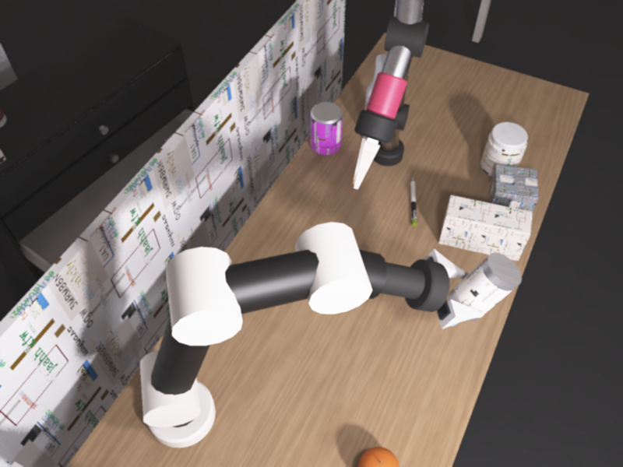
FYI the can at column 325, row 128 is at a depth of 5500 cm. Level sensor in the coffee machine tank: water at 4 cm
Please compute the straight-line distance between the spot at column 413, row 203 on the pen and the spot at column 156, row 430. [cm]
72 cm
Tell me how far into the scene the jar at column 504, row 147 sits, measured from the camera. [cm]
137 cm
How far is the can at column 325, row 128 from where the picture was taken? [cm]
Roughly 142 cm. The 5500 cm figure must have the wrong number or unit.
